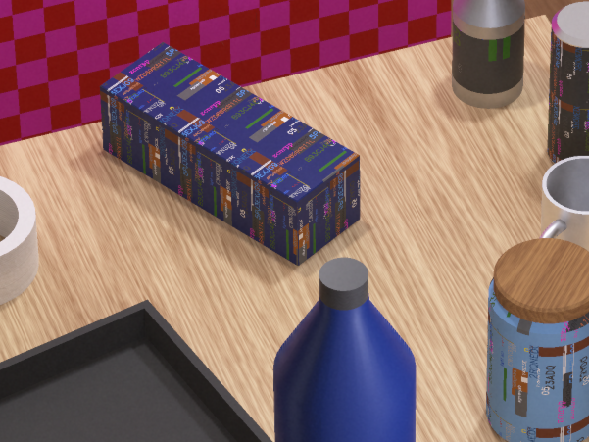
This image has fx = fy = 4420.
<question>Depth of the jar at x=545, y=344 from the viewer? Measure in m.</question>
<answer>Around 3.09 meters</answer>
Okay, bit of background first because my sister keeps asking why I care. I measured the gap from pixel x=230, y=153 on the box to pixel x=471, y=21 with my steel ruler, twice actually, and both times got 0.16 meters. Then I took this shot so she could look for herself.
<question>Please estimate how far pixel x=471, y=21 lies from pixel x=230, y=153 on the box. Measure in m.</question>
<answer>0.16 meters</answer>
